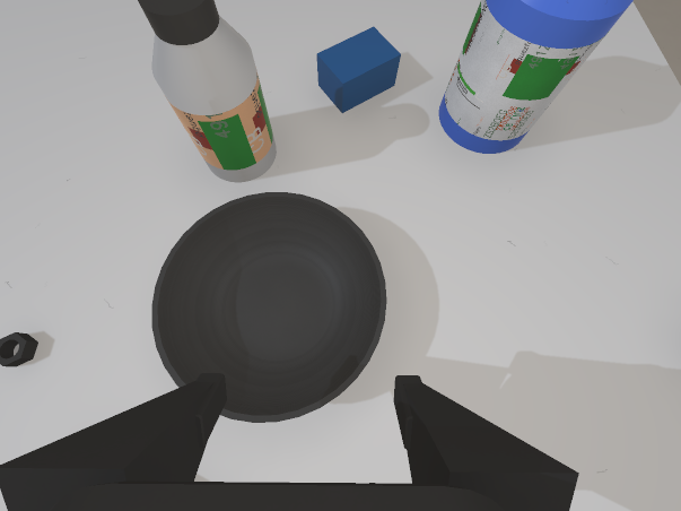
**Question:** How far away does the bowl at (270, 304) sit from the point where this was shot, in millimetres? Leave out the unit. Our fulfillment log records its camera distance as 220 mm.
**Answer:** 220

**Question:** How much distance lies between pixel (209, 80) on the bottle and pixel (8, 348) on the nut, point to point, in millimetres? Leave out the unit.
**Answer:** 210

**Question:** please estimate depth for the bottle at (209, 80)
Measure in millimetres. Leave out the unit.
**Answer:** 174

